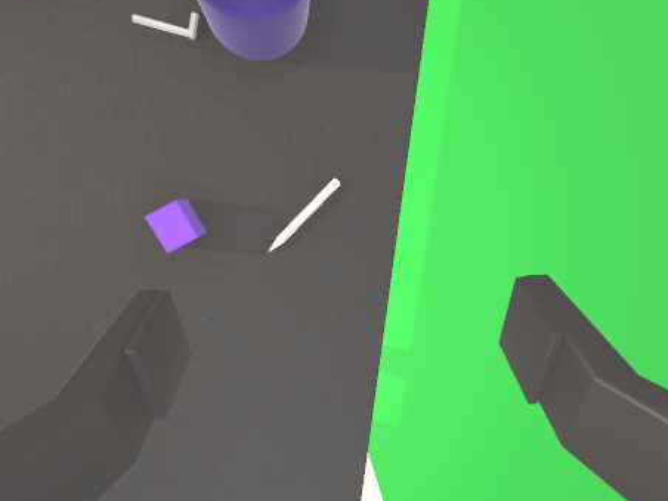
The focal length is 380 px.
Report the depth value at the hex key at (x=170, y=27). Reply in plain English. Depth: 12.3 inches.
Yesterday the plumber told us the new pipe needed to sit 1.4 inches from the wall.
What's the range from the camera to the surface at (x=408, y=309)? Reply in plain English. Roughly 52.2 inches from the viewpoint.
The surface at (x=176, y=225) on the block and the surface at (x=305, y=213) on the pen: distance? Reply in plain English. I'd say 4.3 inches.
